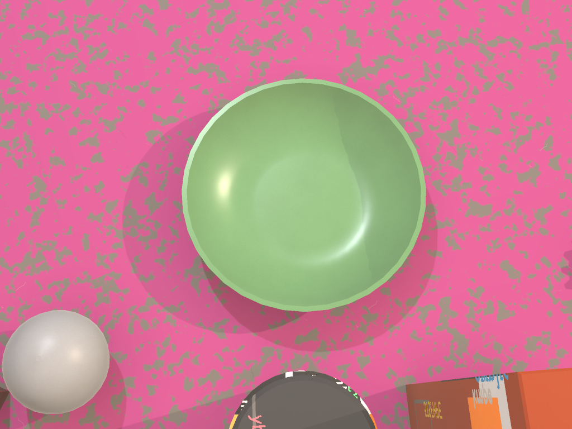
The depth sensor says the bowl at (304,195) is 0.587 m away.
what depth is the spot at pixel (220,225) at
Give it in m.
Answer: Roughly 0.57 m
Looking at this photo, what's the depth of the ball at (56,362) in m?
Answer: Roughly 0.48 m
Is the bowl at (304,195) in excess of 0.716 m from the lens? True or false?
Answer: False
